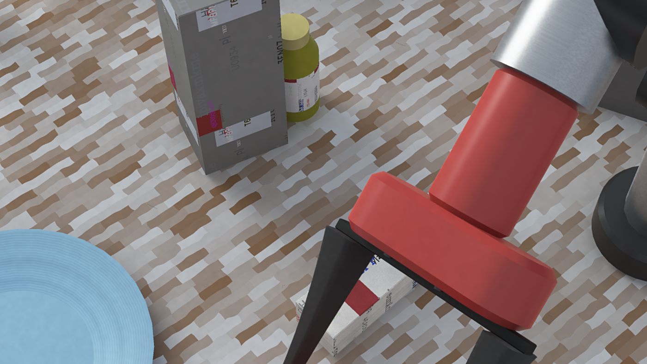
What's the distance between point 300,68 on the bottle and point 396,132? About 11.4cm, straight-line.
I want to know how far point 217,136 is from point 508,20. Looks like 32.3cm.
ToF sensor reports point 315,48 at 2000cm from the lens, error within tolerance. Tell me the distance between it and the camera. I think there's been a mix-up: it looks like 93.6cm, not 2000cm.
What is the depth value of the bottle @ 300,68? Approximately 92.8cm.
